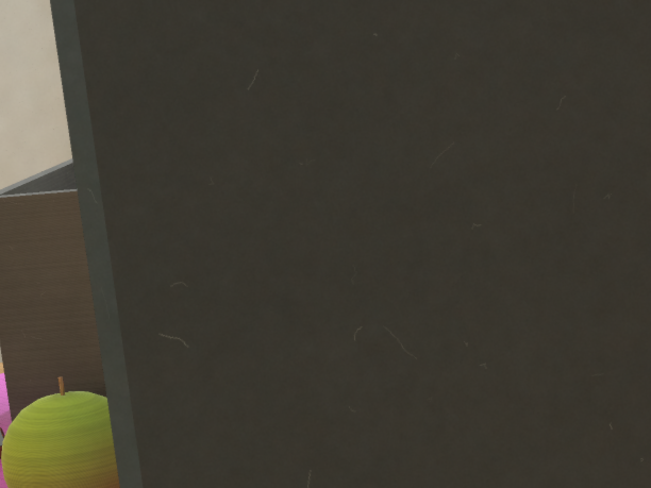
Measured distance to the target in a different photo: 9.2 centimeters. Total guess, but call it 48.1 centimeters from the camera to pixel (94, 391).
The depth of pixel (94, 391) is 140.9 centimeters.
